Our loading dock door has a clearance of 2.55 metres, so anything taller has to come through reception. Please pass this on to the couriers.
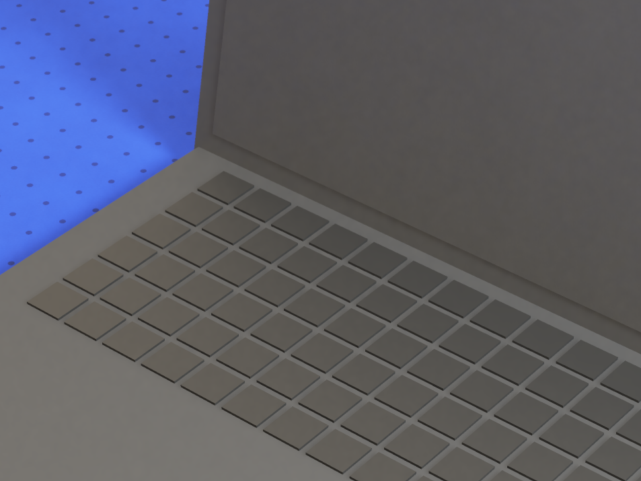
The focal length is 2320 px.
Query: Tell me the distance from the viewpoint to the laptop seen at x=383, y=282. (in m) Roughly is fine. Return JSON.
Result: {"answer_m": 0.87}
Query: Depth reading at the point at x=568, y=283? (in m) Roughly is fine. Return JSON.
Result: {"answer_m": 0.84}
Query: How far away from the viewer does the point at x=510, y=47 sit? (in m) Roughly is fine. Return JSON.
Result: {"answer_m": 0.83}
